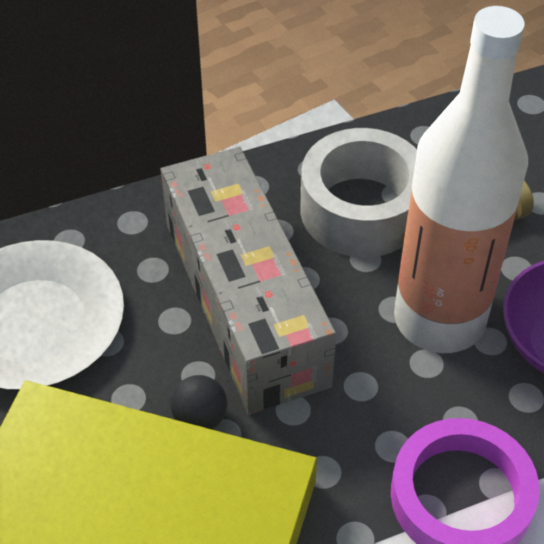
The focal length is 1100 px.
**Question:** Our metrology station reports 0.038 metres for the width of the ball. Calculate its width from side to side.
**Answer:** 0.038 metres

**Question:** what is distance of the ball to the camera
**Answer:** 0.744 metres

